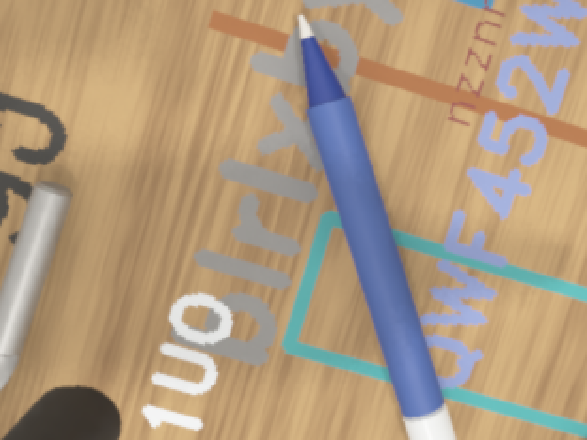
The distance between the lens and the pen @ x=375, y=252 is 20.5 centimetres.
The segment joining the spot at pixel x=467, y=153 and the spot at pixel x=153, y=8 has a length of 8 centimetres.
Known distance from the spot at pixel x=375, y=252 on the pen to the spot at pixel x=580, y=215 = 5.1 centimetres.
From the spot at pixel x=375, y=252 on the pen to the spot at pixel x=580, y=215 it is 5.1 centimetres.
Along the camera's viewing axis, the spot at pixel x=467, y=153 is 20.9 centimetres out.
